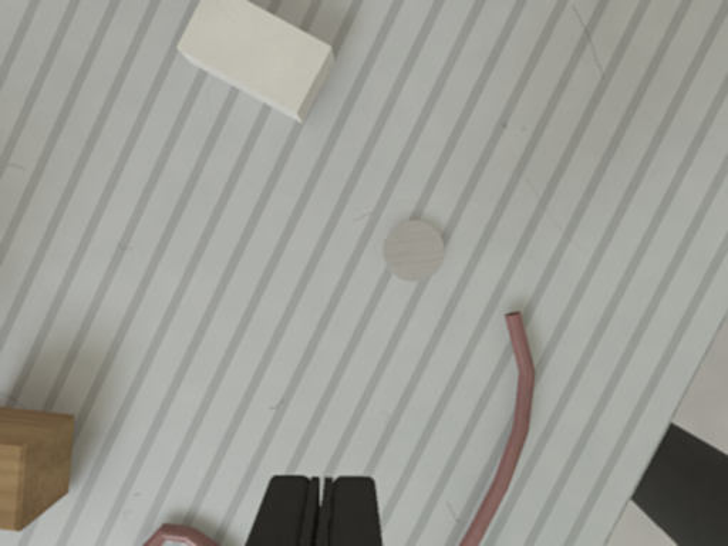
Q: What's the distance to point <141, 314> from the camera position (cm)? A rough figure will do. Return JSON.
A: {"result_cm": 20}
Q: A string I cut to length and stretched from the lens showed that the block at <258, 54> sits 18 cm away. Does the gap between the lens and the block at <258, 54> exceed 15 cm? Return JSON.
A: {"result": true}
